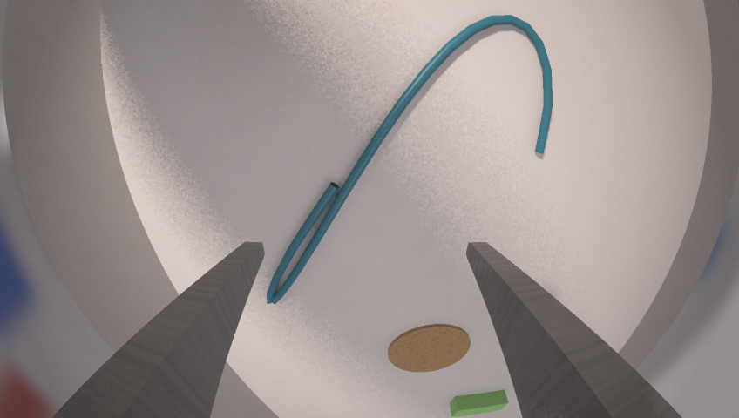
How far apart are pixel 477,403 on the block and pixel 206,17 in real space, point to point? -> ~54.3 centimeters
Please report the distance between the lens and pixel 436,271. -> ~21 centimeters
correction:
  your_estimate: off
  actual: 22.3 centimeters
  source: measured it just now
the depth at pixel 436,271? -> 22.3 centimeters
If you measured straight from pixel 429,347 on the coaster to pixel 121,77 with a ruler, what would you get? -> ~42.6 centimeters
